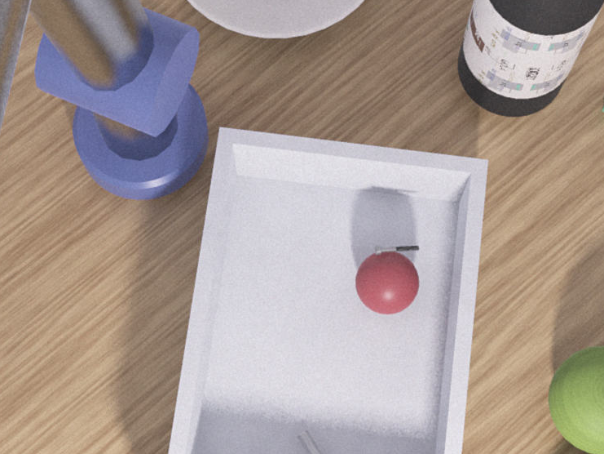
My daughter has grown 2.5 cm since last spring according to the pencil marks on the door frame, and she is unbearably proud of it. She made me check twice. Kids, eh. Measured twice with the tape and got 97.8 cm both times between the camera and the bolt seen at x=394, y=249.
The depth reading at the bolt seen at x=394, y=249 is 97.8 cm.
